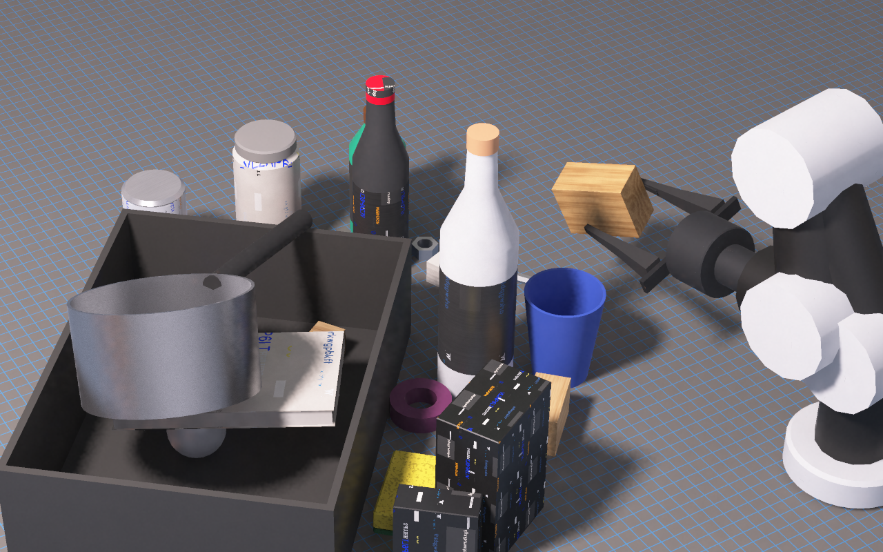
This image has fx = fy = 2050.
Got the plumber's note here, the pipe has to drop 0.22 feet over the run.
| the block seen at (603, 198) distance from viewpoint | 7 feet |
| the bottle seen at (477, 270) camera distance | 6 feet |
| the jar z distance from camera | 7 feet |
